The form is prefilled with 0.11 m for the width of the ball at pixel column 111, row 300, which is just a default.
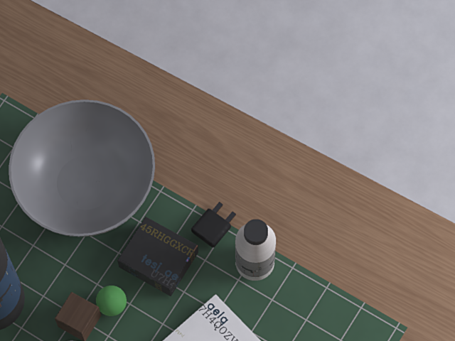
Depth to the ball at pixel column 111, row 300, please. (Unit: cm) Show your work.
True size ~ 3.9 cm
Opposite edges: (96, 300), (126, 300)
Apparent size = 126 - 96 = 30 px
Focal length ~ 1490 px
Depth = focal length * true size / apparent size = 1490 * 3.9 / 30 = 193.7 cm
